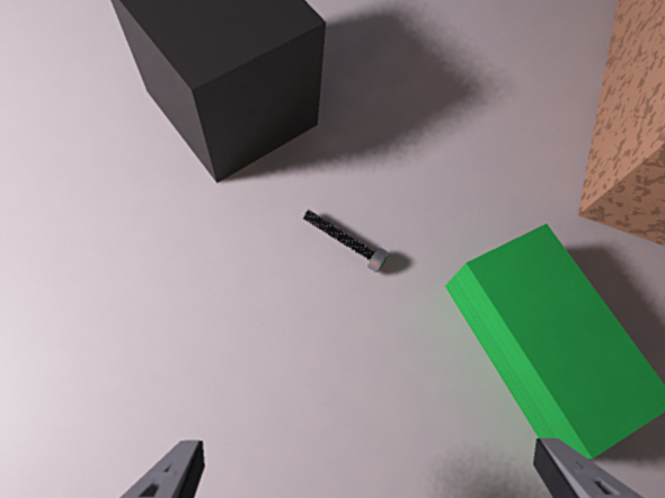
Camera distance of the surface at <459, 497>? Depth: 16.1 centimeters.
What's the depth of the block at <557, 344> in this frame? About 15.9 centimeters from the camera.
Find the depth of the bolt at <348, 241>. It's roughly 18.8 centimeters from the lens.
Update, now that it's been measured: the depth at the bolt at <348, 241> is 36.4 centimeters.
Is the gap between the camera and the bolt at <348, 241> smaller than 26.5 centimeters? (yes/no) no
